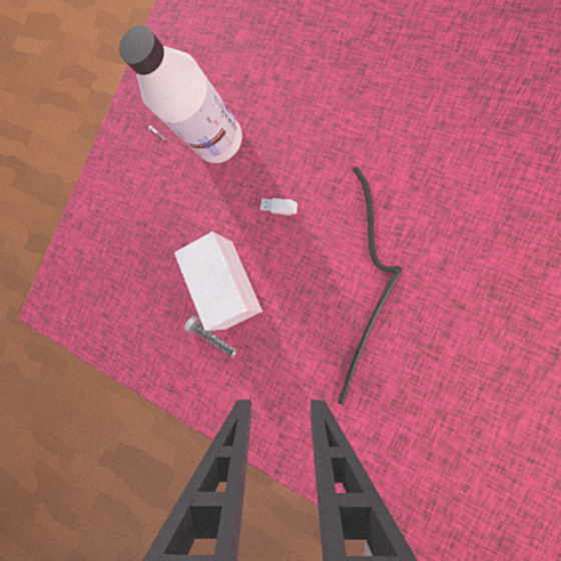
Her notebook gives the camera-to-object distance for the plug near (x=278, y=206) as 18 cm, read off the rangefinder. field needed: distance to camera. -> 18 cm
